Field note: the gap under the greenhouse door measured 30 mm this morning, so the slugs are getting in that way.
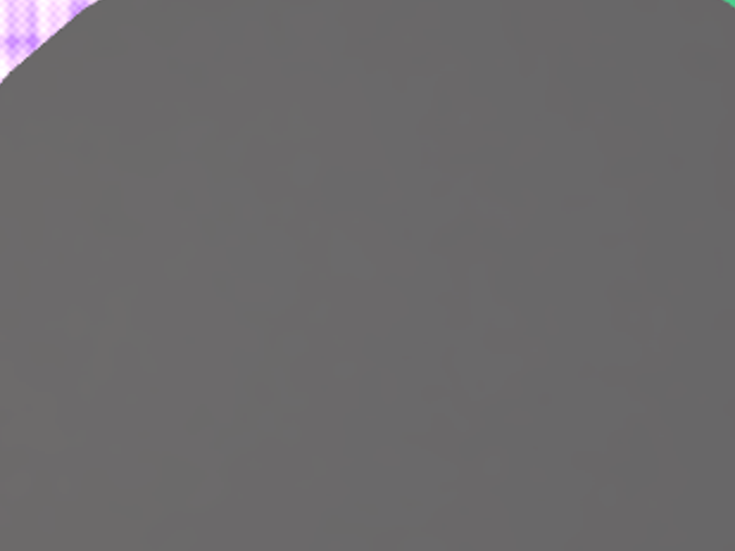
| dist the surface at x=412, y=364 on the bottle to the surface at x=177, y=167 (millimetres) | 8 |
